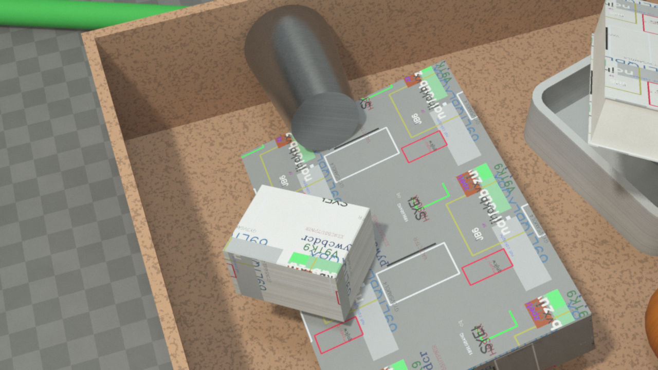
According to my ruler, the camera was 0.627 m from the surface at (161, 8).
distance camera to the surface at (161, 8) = 0.627 m.
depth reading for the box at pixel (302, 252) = 0.432 m.
